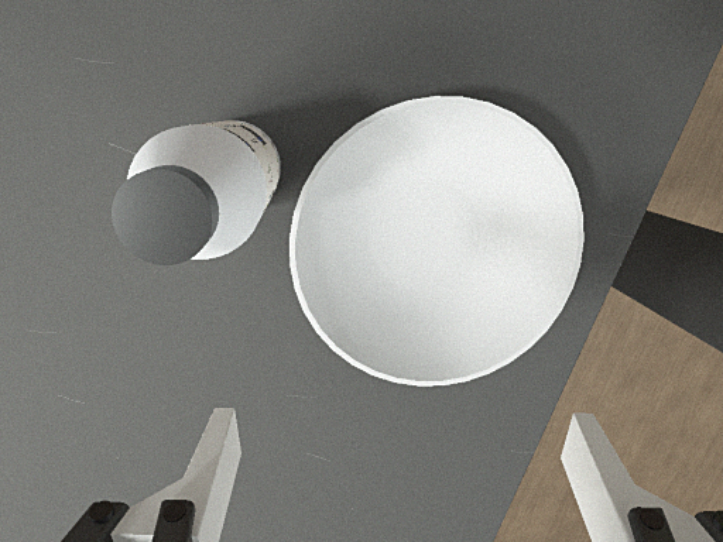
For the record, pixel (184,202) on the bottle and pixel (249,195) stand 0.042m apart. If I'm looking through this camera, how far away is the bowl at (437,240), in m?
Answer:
0.343m
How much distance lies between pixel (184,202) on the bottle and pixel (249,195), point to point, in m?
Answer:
0.042m
